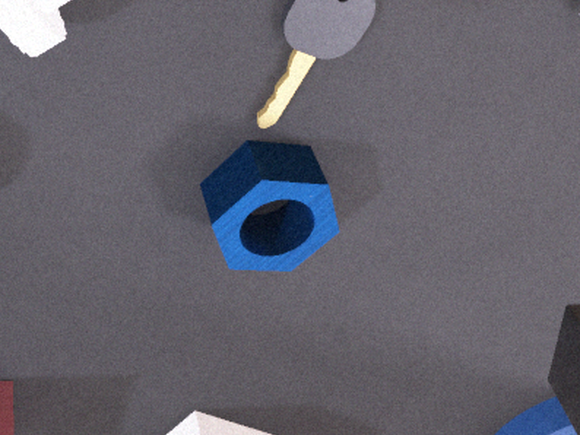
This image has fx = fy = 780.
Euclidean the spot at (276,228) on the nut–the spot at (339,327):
8 centimeters.
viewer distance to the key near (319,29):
22.4 centimeters.
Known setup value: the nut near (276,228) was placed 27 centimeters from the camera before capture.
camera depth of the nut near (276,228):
27 centimeters.
